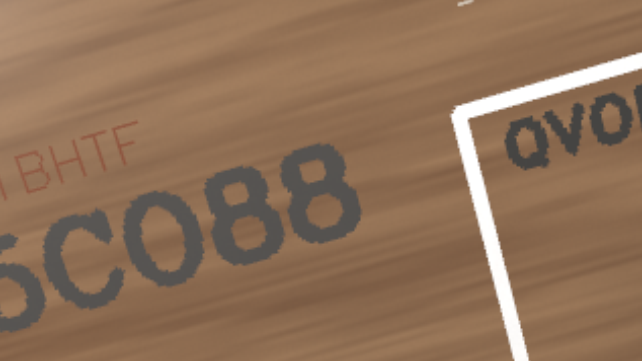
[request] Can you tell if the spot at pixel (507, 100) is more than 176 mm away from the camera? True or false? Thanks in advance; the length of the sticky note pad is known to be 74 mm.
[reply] False
